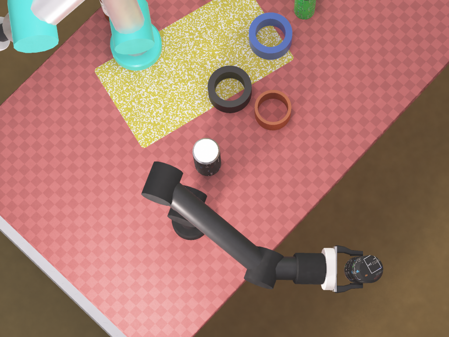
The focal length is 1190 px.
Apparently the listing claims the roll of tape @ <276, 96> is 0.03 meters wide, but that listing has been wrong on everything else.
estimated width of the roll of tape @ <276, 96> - 0.09 meters
